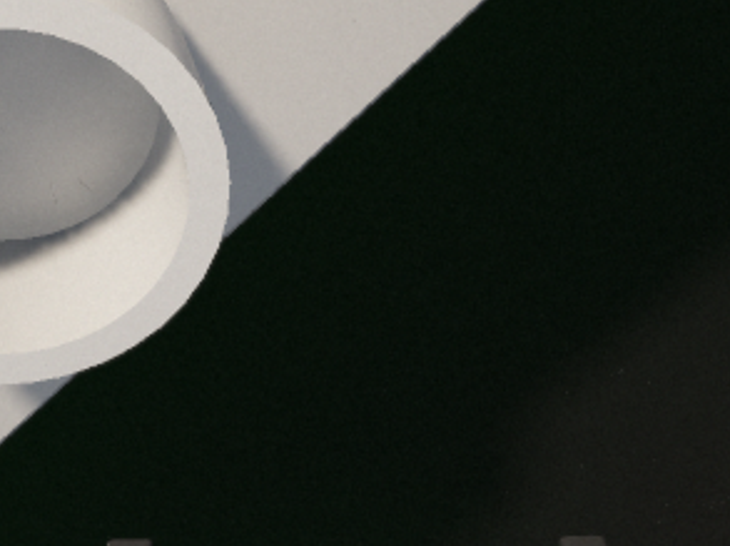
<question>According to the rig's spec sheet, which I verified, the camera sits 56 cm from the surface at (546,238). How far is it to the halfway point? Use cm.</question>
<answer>28 cm</answer>
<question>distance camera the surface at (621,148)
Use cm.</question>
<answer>around 56.2 cm</answer>
